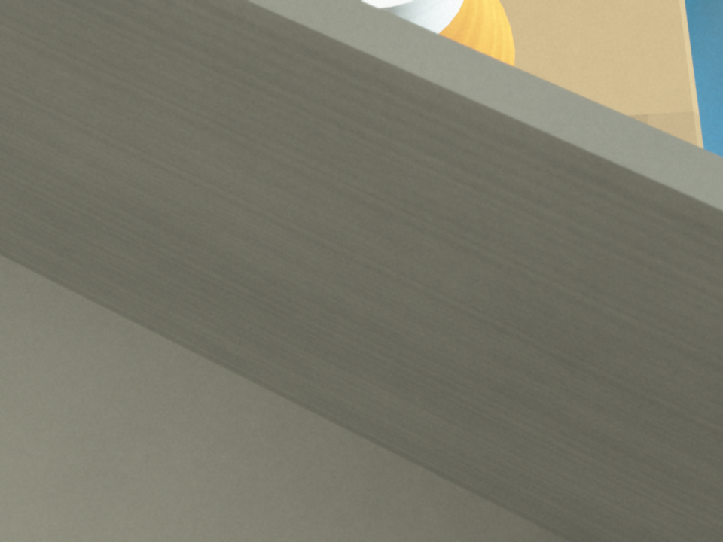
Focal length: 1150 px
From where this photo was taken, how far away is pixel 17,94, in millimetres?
156 mm
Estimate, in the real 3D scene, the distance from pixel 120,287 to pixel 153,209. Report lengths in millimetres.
68 mm
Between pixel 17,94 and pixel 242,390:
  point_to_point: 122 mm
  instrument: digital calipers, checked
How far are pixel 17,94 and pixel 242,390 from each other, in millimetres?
122 mm
